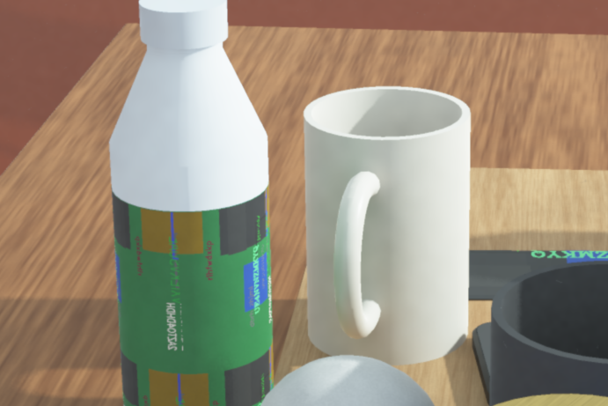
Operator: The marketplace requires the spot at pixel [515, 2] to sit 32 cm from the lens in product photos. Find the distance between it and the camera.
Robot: 376 cm
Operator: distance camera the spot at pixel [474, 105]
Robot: 113 cm
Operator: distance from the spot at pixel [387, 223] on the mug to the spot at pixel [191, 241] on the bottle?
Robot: 11 cm
